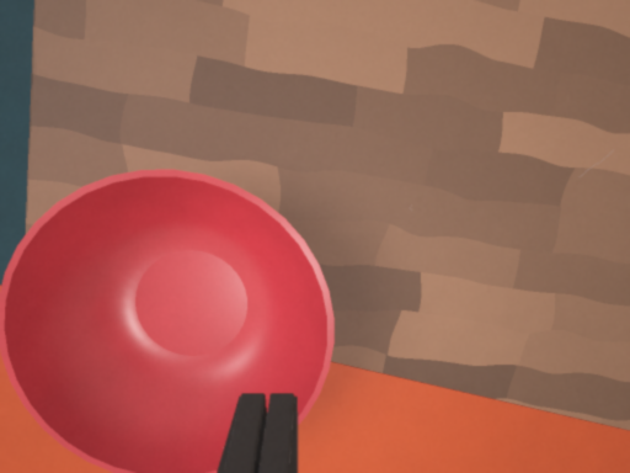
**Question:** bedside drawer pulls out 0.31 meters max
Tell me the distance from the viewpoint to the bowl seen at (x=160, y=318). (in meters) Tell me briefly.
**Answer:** The camera sees the bowl seen at (x=160, y=318) at a depth of 0.24 meters.

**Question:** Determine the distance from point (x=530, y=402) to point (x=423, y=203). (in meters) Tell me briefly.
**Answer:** The segment joining point (x=530, y=402) and point (x=423, y=203) has a length of 0.148 meters.

